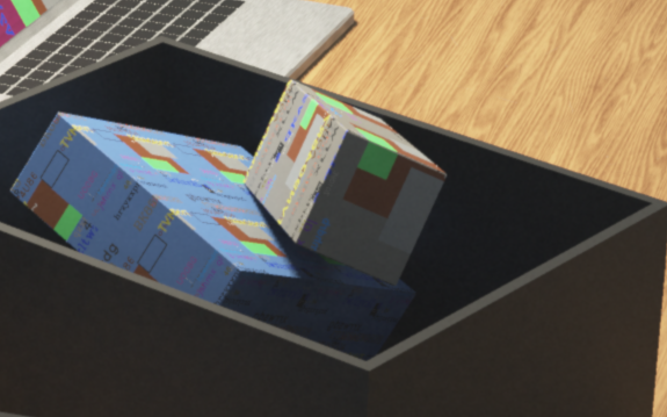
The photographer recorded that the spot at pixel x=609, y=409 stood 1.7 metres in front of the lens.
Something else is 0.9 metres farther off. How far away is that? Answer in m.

Going by the figure you gave, it's 2.6 metres.

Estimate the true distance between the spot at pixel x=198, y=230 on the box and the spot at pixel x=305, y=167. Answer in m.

0.06 metres

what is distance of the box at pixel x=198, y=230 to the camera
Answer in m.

1.65 metres.

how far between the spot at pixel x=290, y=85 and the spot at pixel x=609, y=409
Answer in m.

0.24 metres

